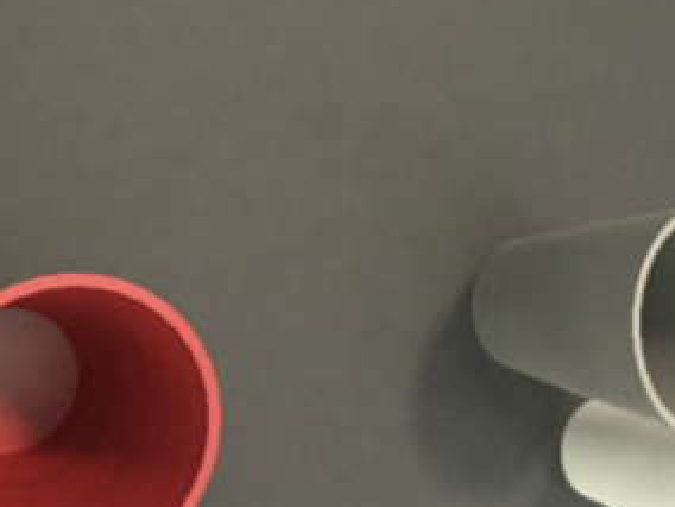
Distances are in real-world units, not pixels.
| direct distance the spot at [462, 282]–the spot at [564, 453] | 10.3 centimetres |
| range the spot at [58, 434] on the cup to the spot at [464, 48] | 24.1 centimetres |
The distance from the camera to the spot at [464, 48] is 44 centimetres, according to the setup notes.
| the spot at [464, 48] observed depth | 44 centimetres |
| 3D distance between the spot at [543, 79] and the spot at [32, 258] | 27.5 centimetres |
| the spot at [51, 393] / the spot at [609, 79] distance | 33.6 centimetres |
